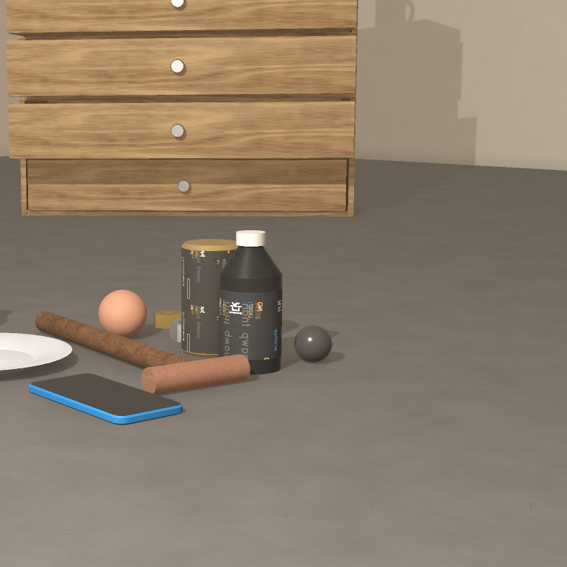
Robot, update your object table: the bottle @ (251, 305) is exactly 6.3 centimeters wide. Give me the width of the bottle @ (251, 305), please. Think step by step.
True size ≈ 6.3 cm (from the question)
No estimate is needed, so the answer is 6.3 cm.
